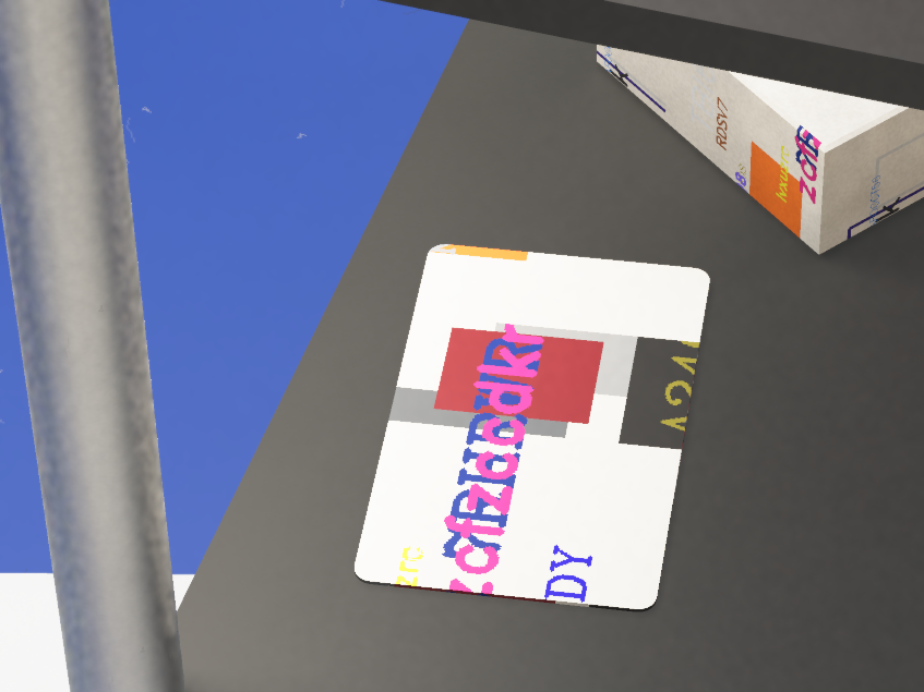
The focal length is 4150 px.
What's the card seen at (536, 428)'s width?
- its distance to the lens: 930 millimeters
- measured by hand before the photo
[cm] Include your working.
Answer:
Depth = 93.0 cm (as stated)
Endpoints: (393, 402), (681, 451)
Apparent size = sqrt((681 - 393)^2 + (451 - 402)^2) = 292 px
True size = depth * apparent size / focal length = 93.0 * 292 / 4150 = 6.5 cm
